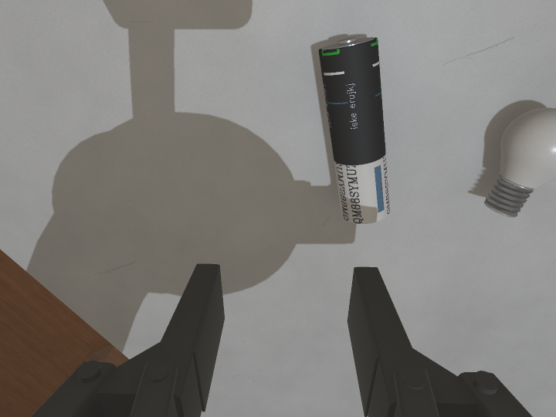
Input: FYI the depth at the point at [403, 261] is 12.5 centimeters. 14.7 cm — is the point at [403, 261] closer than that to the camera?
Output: Yes.
